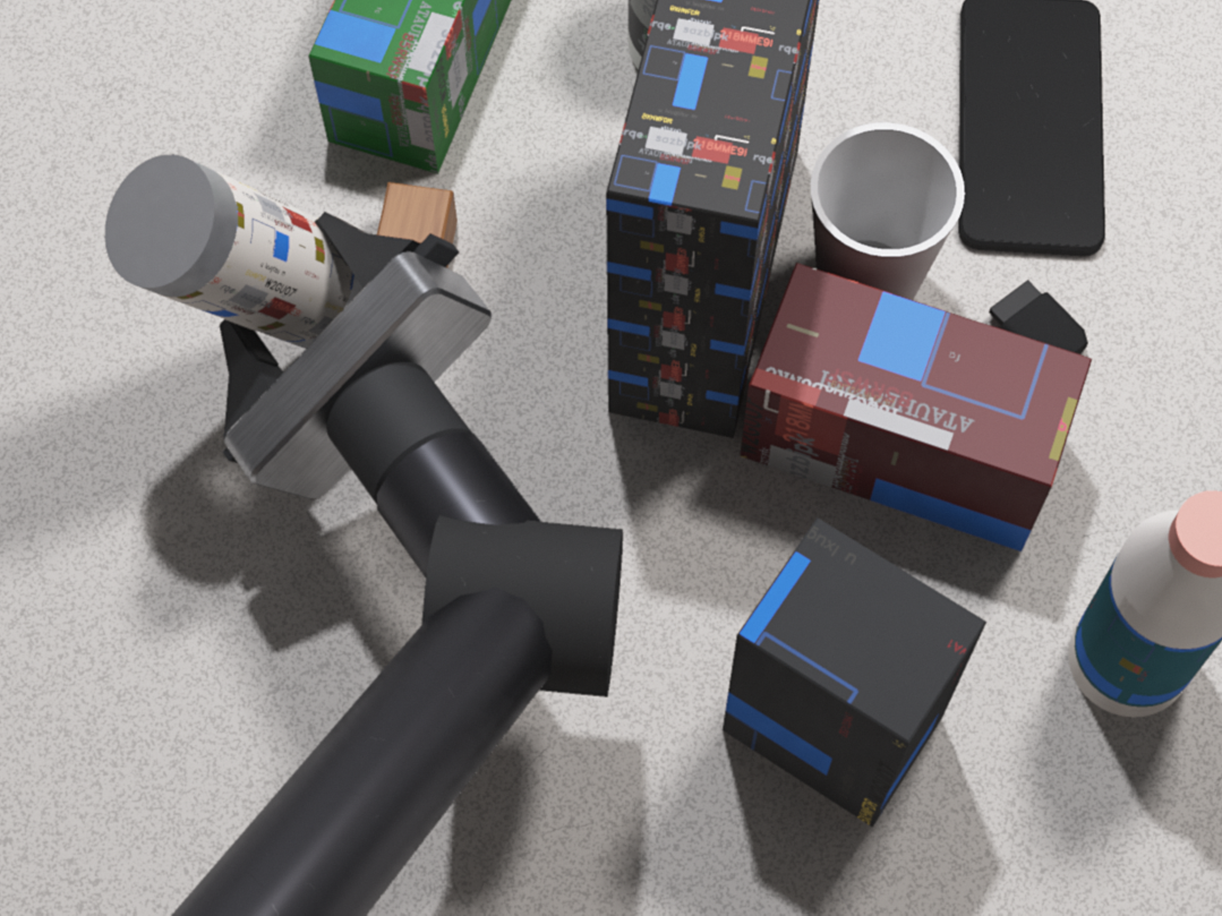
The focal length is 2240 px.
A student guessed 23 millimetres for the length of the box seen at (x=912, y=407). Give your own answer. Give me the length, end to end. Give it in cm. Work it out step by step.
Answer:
Depth ≈ 93.9 cm
Opposite edges: (760, 356), (1060, 456)
Span in pixels = √((1060 - 760)² + (456 - 356)²) = 316 px
Actual span = depth × span in pixels / focal length = 93.9 × 316 / 2240 = 13.2 cm
